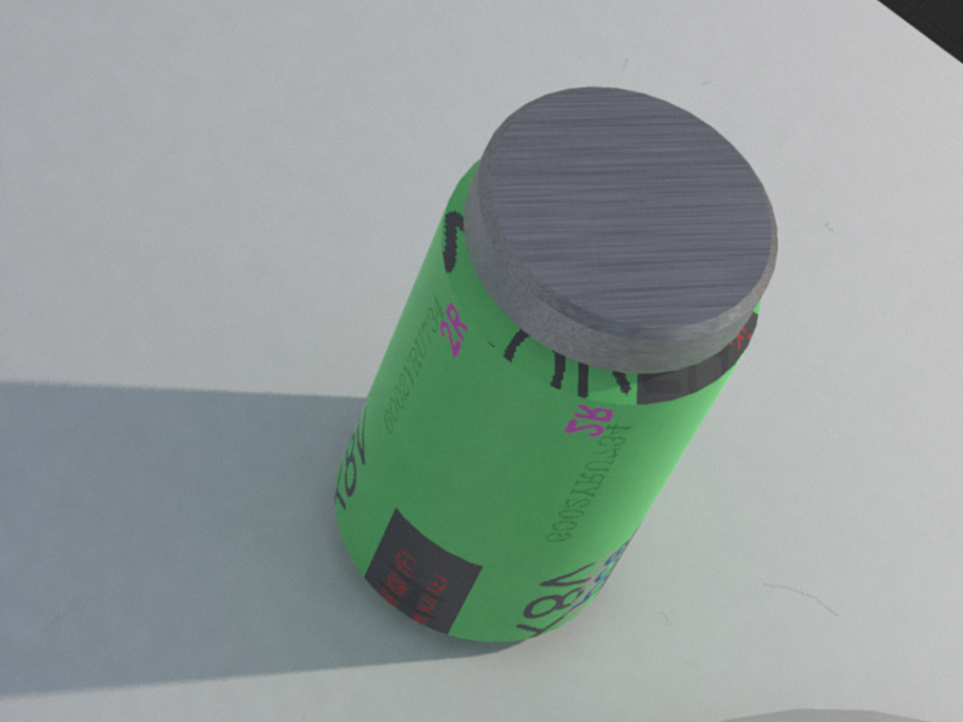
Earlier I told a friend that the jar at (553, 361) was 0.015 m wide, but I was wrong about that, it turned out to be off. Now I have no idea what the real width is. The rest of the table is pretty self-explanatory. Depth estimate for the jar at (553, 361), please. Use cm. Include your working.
Physical span ≈ 6.5 cm
Edge pixels: (405, 304), (699, 427)
Apparent span = √((699 − 405)² + (427 − 304)²) = 319 px
Focal length ≈ 2730 px
Distance from the camera = focal length × physical span / apparent span = 2730 × 6.5 / 319 = 55.6 cm
